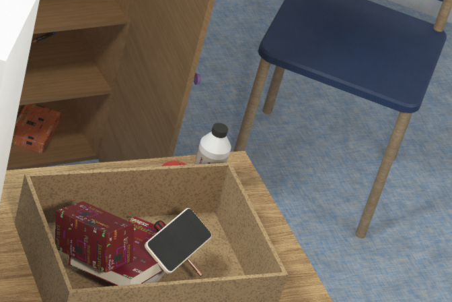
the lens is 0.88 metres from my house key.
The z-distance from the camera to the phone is 3.01 metres.
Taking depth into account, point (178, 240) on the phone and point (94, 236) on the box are 0.18 metres apart.
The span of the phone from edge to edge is 0.07 metres.
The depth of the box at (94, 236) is 2.89 metres.
